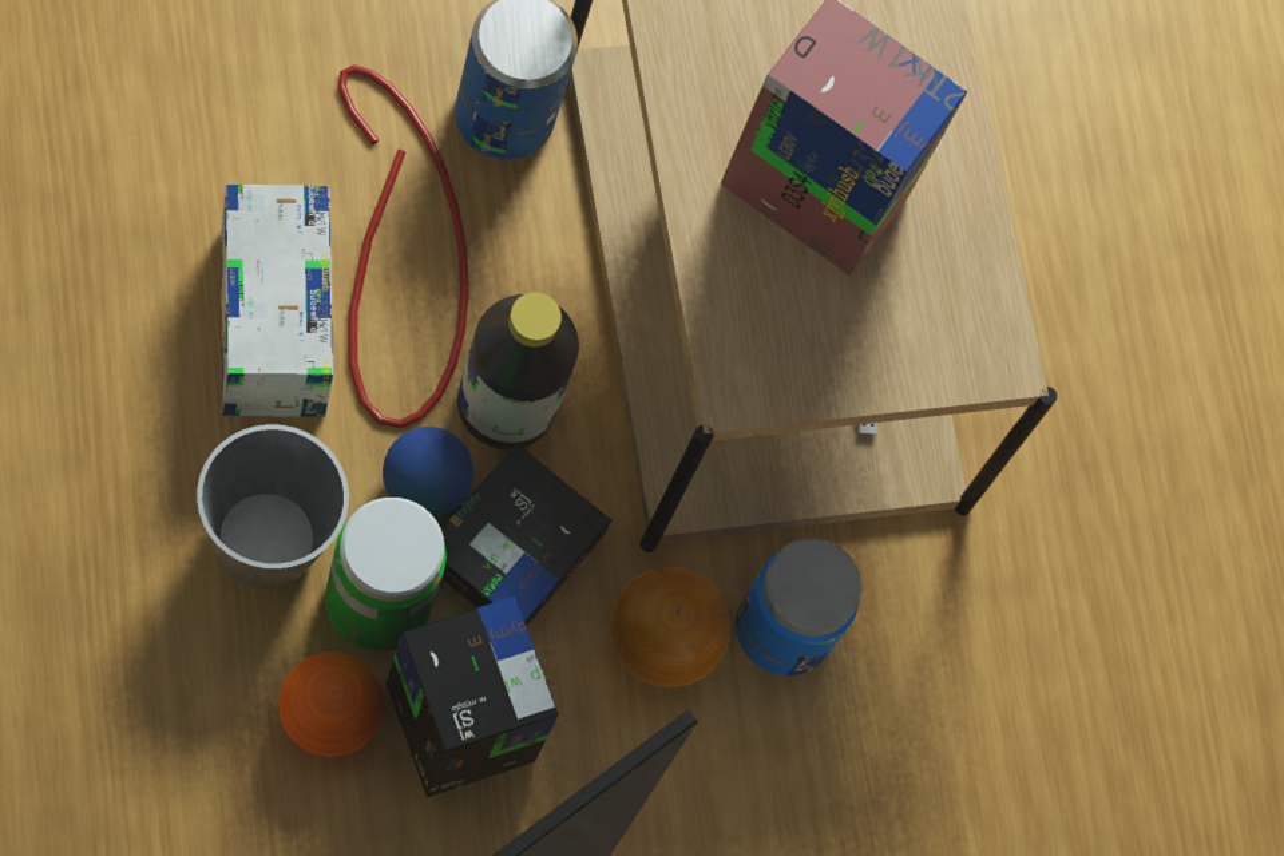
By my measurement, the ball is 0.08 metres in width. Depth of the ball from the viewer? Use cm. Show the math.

Actual size = 8.0 cm, as given
Edge pixels: (388, 449), (469, 487)
Apparent size = sqrt((469 - 388)^2 + (487 - 449)^2) = 89 px
Focal length: about 3550 px
Distance = focal length * actual size / apparent size = 3550 * 8.0 / 89 = 319.1 cm
